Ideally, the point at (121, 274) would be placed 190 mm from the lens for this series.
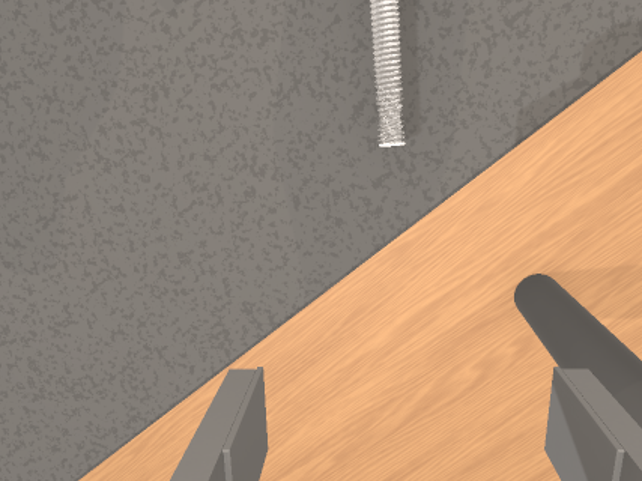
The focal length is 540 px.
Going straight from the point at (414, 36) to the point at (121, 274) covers 178 mm.
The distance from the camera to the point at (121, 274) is 276 mm.
